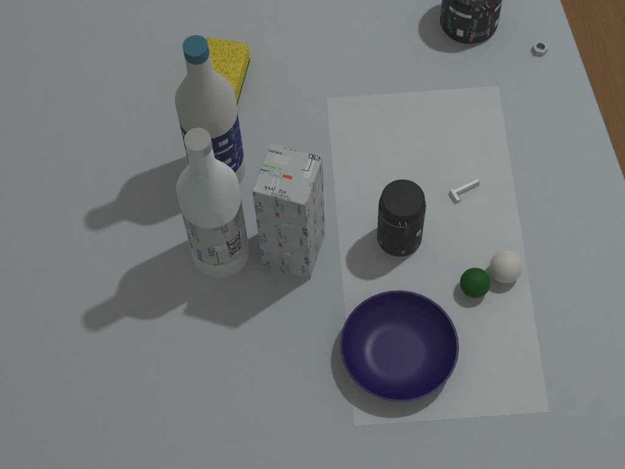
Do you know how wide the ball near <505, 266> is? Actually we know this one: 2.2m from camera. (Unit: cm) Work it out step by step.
Depth ≈ 220.0 cm (given)
Endpoints: (489, 266), (522, 266)
Size in pixels = 522 - 489 = 33 px
Focal length ≈ 1260 px
Physical size = depth × size in pixels / focal length = 220.0 × 33 / 1260 = 5.8 cm
